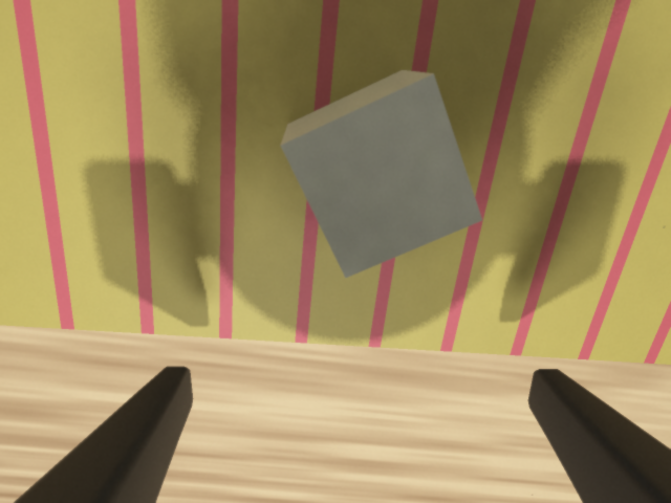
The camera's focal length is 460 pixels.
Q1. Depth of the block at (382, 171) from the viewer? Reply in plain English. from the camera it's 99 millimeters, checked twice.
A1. Depth: 99 millimeters.

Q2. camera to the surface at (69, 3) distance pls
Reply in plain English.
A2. 114 millimeters.

